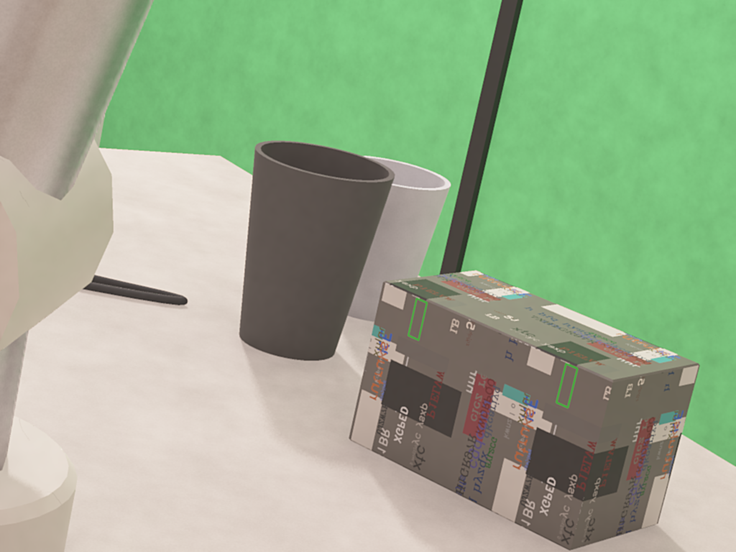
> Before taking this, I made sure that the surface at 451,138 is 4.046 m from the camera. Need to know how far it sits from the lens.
4.046 m
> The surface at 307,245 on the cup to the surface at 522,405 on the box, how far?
around 0.188 m
